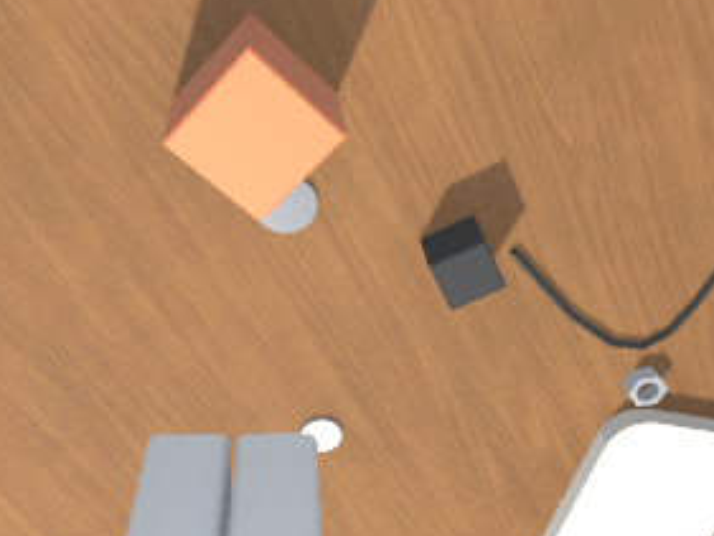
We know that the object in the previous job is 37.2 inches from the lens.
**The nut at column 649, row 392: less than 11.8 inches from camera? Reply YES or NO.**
NO.

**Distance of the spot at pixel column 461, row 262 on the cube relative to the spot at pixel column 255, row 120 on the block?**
Approx. 4.2 inches.

